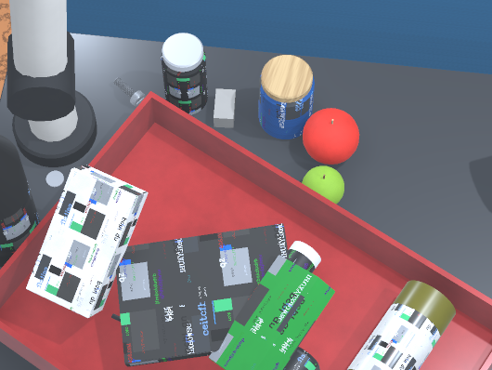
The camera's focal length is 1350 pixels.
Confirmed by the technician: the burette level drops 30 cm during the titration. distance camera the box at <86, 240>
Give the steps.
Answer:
Real size ≈ 10.5 cm
Edges: (49, 226), (123, 255)
Apparent size = √((123 − 49)² + (255 − 226)²) = 79 px
Distance from the camera = focal length × real size / apparent size = 1350 × 10.5 / 79 = 179.4 cm
